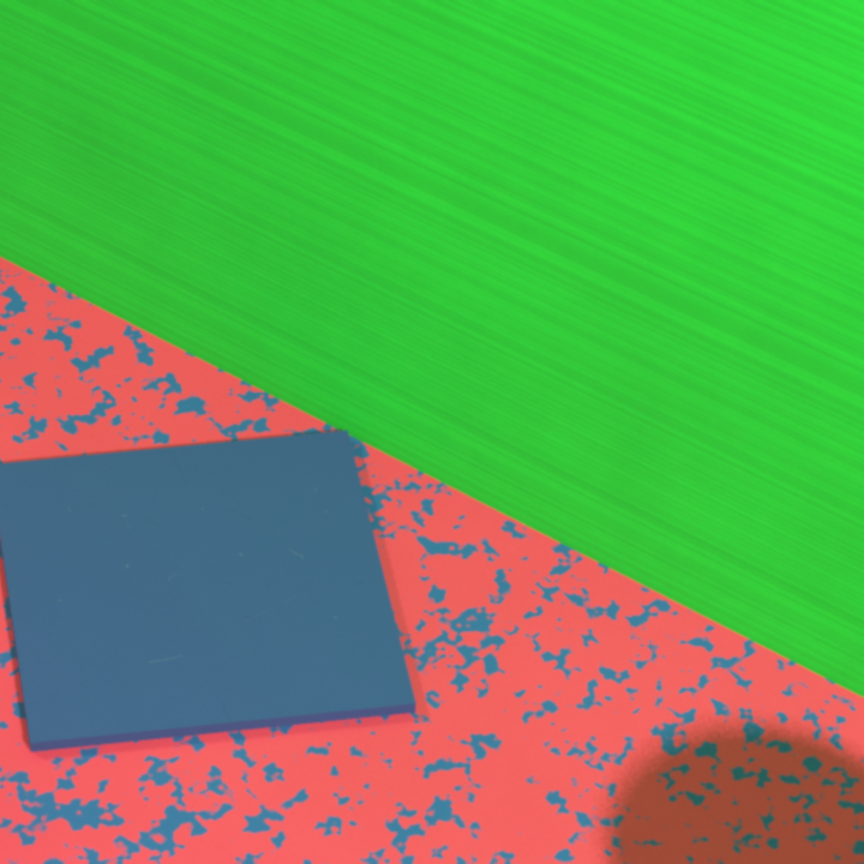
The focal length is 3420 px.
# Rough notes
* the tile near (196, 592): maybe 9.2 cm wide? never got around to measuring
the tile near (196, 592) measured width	8.3 cm
